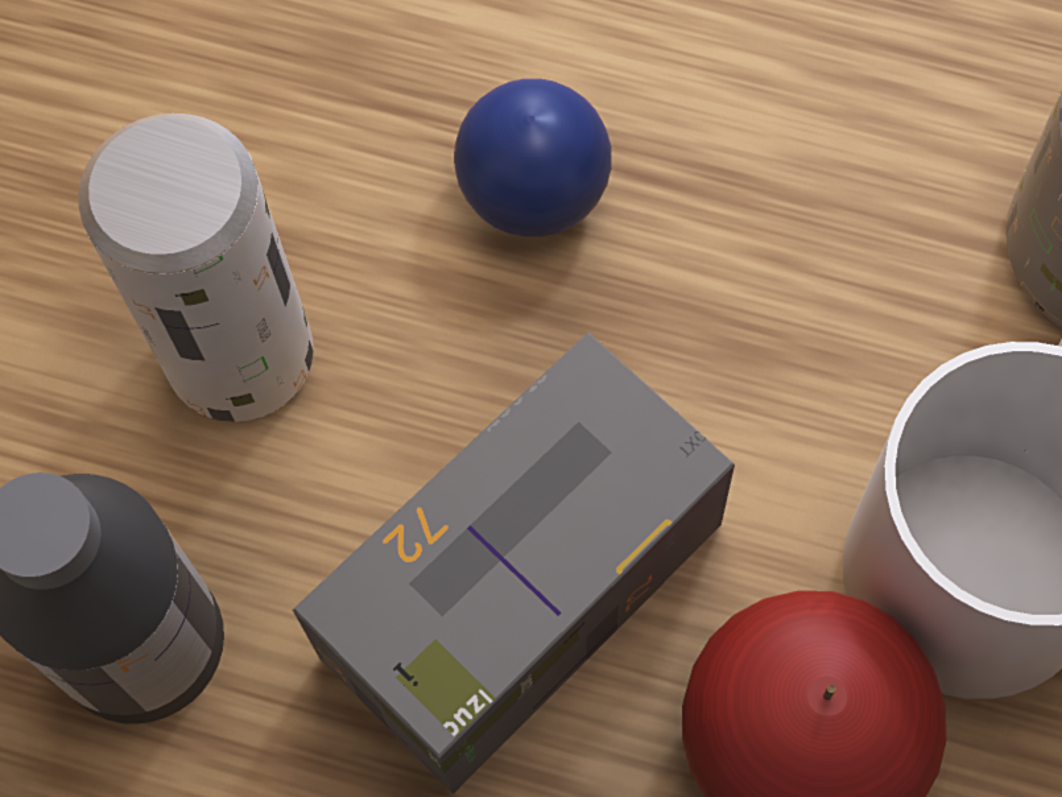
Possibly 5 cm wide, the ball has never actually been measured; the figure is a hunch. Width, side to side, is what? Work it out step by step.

Distance ≈ 67.0 cm
Edges: (454, 157), (610, 157)
Span in the image = 610 − 454 = 156 px
Focal length ≈ 1910 px
Physical span = distance × span in the image / focal length = 67.0 × 156 / 1910 = 5.5 cm
